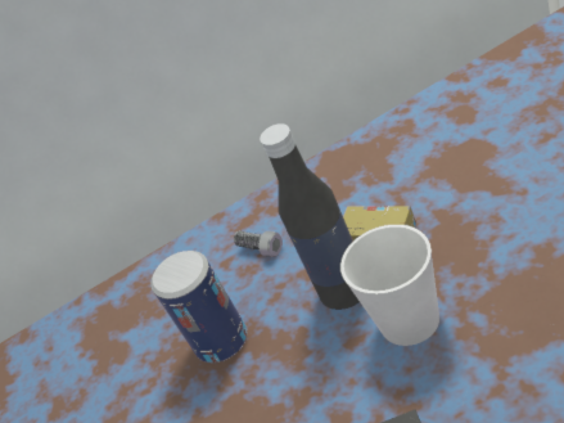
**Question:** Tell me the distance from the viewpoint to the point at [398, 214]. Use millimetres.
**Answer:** 988 millimeters

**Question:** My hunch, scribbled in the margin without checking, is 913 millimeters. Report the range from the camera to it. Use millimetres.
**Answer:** 988 millimeters

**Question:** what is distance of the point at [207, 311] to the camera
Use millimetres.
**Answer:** 906 millimeters

